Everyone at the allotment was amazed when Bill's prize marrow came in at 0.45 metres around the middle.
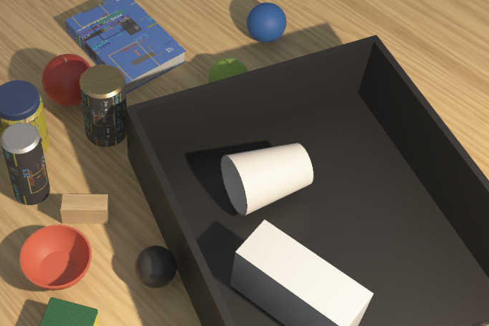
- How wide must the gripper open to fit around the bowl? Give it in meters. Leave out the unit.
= 0.094
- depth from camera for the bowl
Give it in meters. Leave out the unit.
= 1.086
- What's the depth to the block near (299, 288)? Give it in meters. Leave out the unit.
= 0.954
